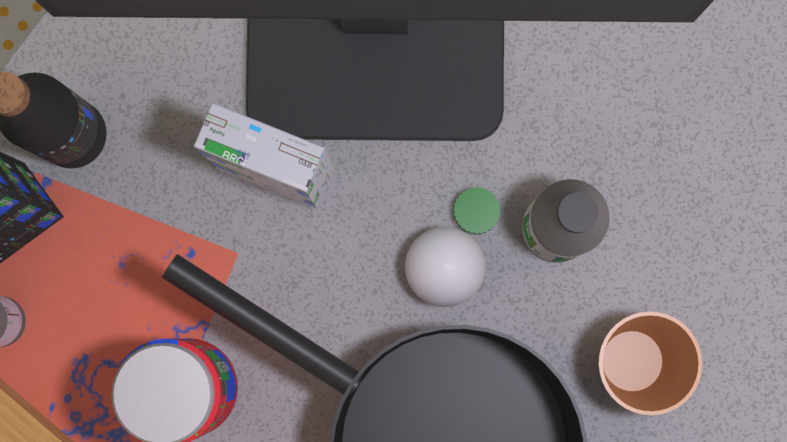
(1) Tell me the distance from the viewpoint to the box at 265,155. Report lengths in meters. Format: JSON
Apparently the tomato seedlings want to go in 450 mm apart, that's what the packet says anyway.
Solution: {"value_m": 1.179}
